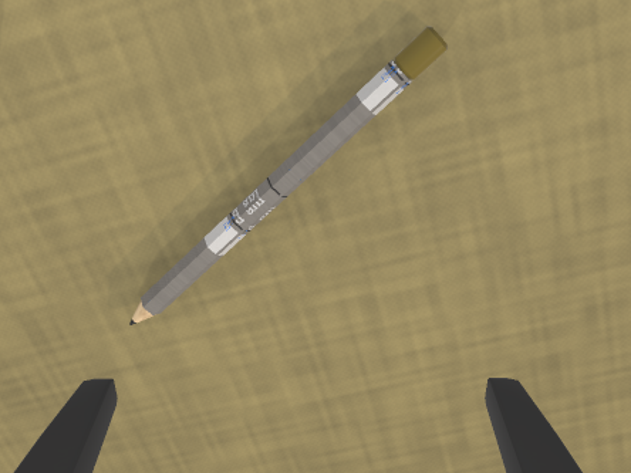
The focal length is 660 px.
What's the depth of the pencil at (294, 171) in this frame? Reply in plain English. The camera sees the pencil at (294, 171) at a depth of 20 cm.
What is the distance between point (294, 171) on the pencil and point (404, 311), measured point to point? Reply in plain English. Straight-line distance, point (294, 171) on the pencil to point (404, 311): 6.7 cm.
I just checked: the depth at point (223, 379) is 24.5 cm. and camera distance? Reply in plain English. Measured from the camera, point (223, 379) is 24.5 cm away.
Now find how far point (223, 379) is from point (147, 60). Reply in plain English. Measured point to point, point (147, 60) and point (223, 379) are 11.8 cm apart.
